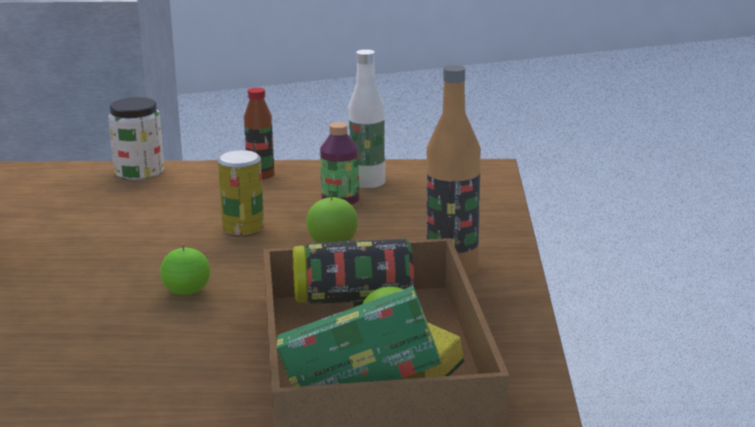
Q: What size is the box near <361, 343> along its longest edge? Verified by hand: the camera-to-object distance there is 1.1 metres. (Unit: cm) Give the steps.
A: Depth = 110.0 cm, as given
Edge pixels: (288, 375), (427, 324)
Size in the image = sqrt((427 - 288)^2 + (375 - 324)^2) = 148 px
Focal length ≈ 1200 px
Physical size = depth * size in the image / focal length = 110.0 * 148 / 1200 = 13.6 cm
